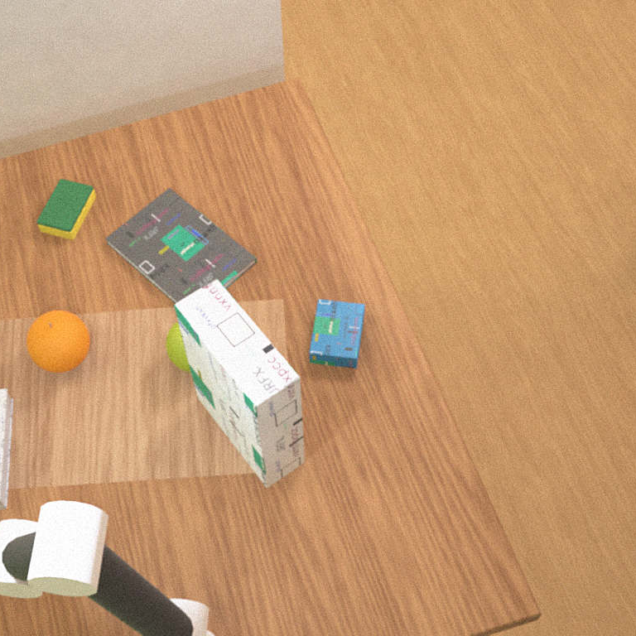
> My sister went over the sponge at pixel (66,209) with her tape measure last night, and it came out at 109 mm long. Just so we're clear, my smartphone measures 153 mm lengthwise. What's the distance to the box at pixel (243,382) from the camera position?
1295 mm
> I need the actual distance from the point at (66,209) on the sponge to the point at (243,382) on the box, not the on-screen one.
649 mm
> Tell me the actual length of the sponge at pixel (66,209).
109 mm
